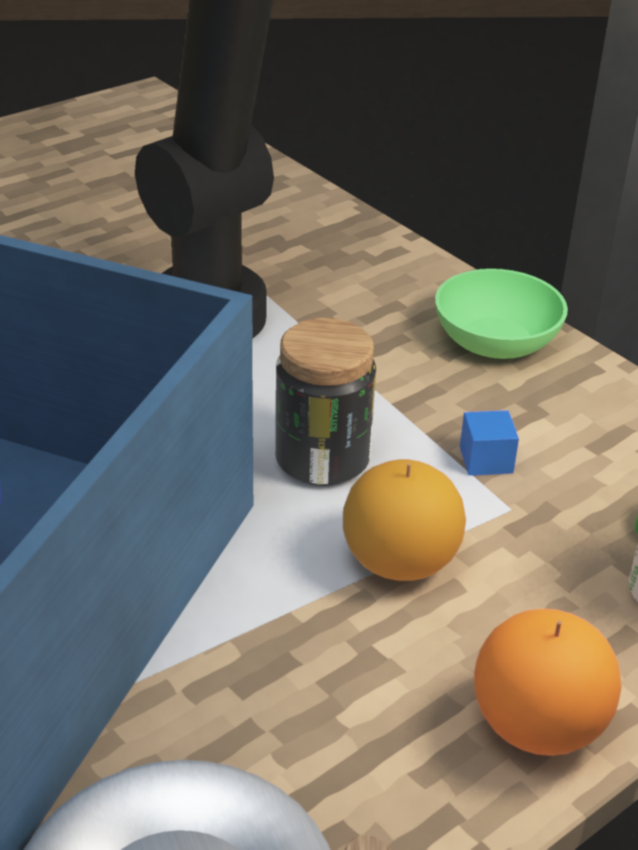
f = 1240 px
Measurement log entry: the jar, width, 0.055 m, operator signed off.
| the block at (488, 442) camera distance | 0.721 m. |
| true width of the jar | 0.055 m. |
